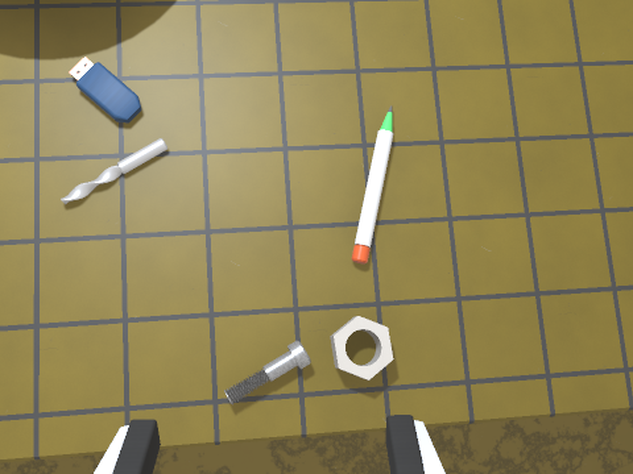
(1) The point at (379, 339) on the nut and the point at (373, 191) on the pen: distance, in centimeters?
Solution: 8.9 cm.
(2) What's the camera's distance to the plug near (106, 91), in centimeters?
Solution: 38.6 cm.
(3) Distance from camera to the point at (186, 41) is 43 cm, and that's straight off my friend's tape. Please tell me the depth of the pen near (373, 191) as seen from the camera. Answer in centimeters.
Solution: 41.3 cm.
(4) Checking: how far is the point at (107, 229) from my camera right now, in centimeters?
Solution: 40.3 cm.
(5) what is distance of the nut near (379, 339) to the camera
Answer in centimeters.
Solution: 39 cm.
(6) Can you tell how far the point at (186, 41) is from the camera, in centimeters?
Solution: 43 cm.
